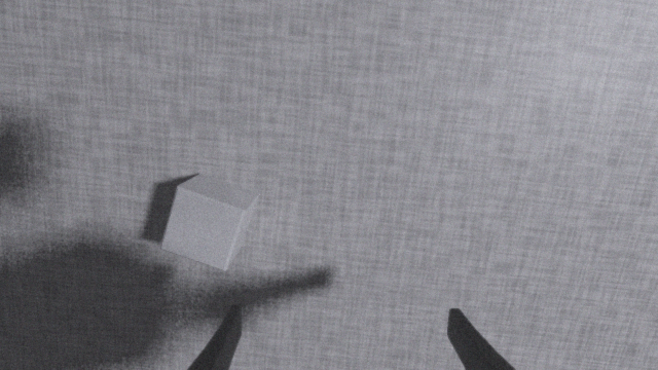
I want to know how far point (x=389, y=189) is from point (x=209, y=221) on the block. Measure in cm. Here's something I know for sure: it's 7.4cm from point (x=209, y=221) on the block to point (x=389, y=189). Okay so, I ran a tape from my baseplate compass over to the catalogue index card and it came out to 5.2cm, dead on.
7.4cm
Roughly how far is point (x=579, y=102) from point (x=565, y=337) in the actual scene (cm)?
10.8cm
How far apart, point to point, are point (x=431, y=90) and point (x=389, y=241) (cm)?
6.6cm
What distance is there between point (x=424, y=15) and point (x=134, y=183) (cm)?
13.8cm
